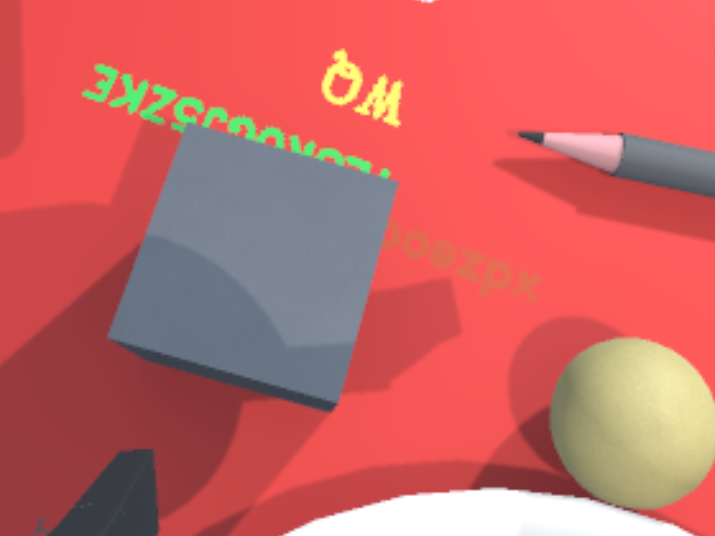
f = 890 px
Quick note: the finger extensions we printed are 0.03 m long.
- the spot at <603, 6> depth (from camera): 0.29 m
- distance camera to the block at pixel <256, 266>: 0.21 m
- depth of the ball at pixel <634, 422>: 0.22 m
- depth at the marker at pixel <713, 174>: 0.26 m
